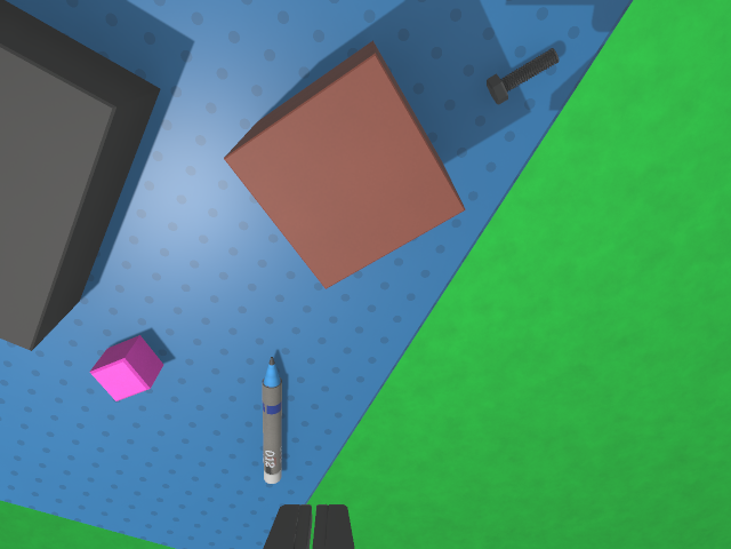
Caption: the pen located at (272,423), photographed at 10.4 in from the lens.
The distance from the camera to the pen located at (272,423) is 10.4 in.
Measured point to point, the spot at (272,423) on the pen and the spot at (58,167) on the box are 6.3 in apart.
